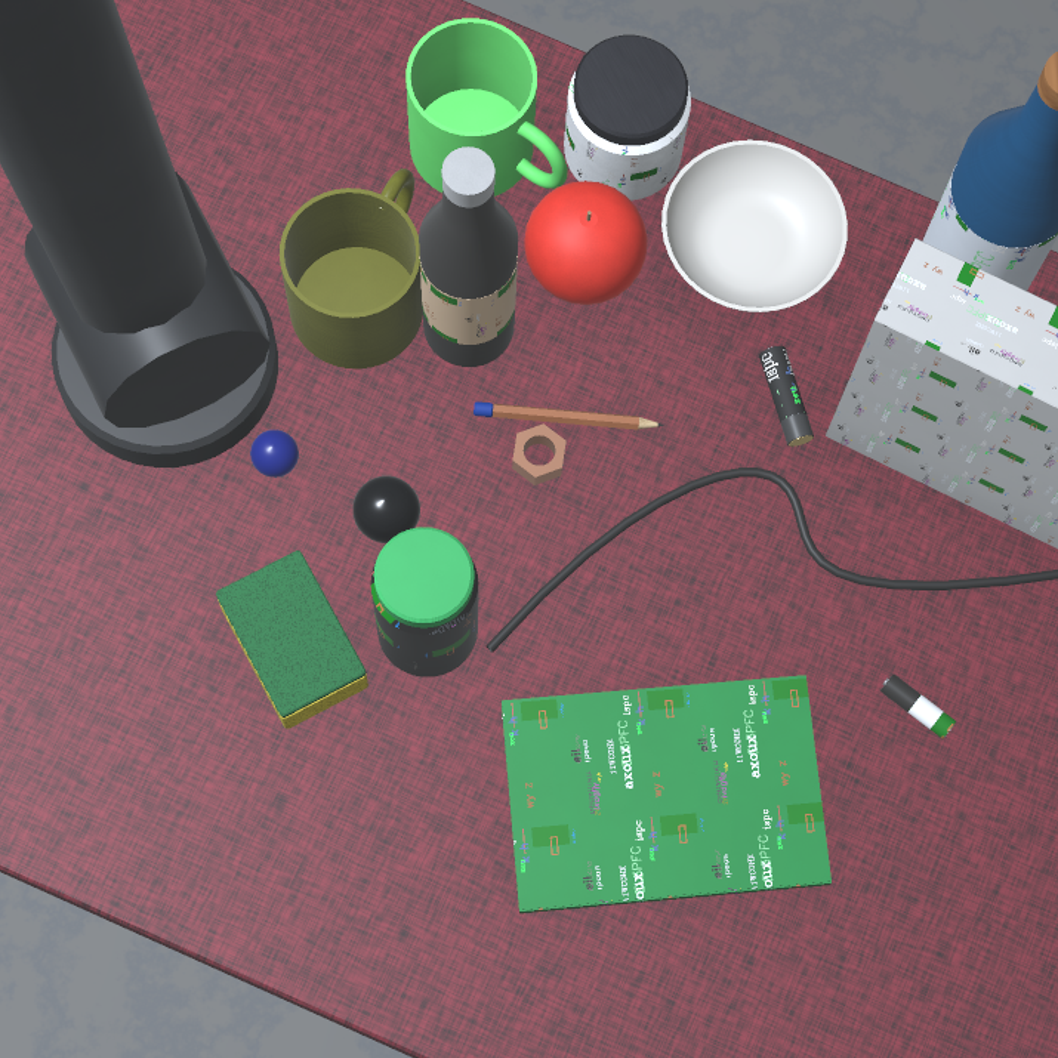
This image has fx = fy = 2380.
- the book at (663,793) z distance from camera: 1.48 m
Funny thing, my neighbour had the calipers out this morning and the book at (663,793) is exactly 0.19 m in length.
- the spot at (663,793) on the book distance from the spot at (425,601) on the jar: 0.21 m
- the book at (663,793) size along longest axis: 0.19 m
